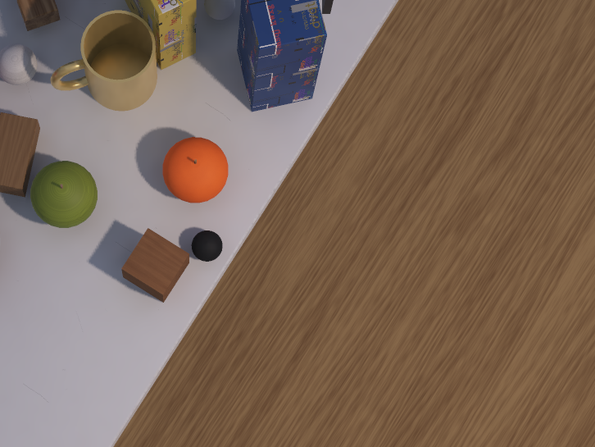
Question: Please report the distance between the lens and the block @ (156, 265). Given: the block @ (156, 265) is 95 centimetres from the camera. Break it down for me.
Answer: Distance from the camera = 95.0 cm, as given
Answer: 95.0 cm
